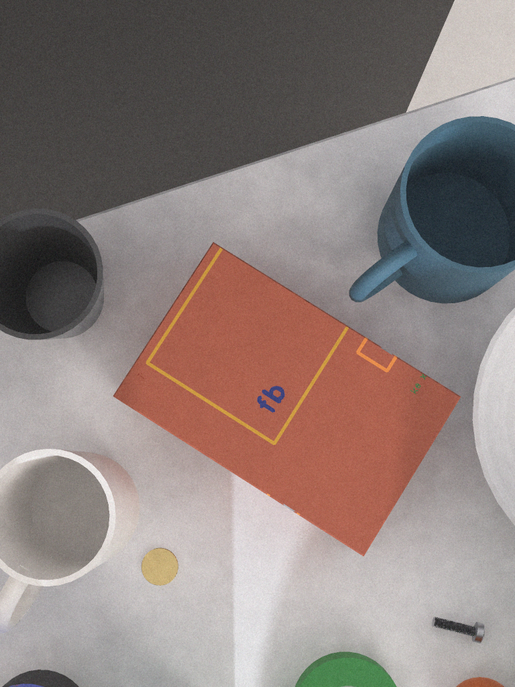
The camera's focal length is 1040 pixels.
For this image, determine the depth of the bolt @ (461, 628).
23.4 inches
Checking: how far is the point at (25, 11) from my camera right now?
30.6 inches
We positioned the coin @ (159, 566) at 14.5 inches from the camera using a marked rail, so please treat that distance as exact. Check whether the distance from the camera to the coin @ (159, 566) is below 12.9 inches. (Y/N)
N
